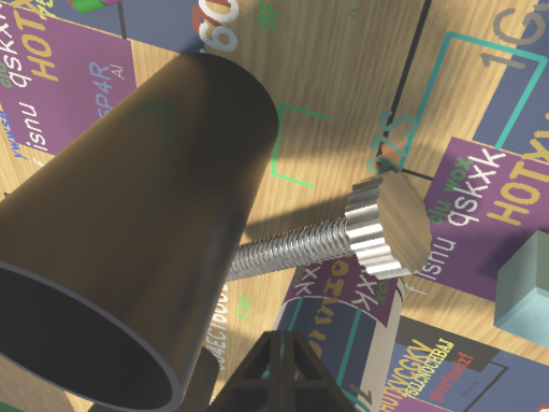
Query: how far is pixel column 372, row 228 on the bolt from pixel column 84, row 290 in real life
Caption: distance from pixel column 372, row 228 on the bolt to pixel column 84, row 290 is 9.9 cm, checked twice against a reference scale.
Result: 9.9 cm, going by the figure you gave.
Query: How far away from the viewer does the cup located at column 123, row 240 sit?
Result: 13.3 cm from the camera.
